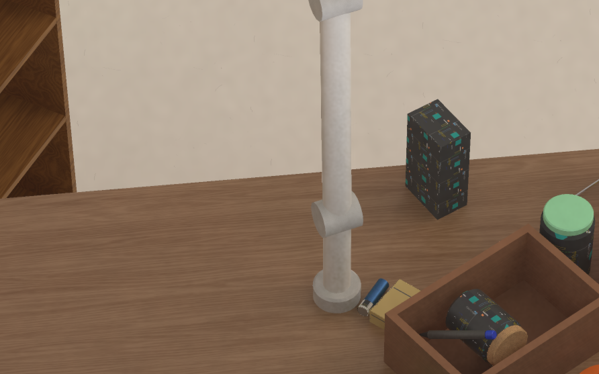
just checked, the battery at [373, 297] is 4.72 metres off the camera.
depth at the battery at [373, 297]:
4.72 metres
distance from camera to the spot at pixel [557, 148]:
6.1 metres
